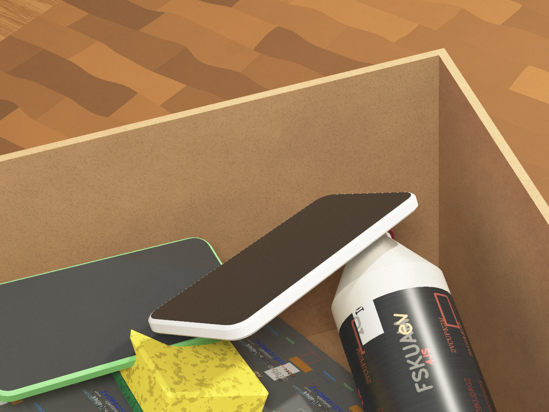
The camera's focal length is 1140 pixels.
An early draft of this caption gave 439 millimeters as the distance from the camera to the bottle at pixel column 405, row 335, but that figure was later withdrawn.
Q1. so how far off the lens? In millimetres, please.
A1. 592 millimeters

